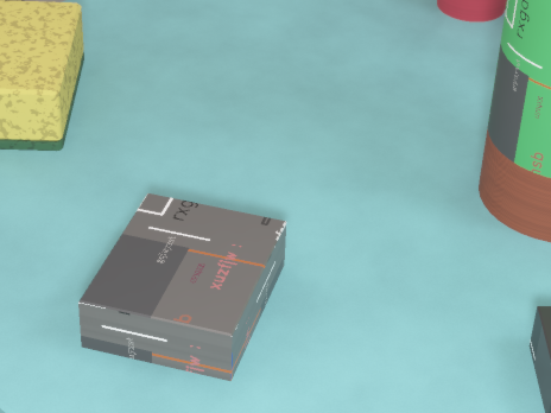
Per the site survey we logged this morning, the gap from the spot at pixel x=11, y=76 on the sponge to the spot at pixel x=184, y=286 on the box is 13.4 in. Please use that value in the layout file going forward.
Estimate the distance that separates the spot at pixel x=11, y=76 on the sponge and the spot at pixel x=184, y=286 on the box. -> 13.4 in
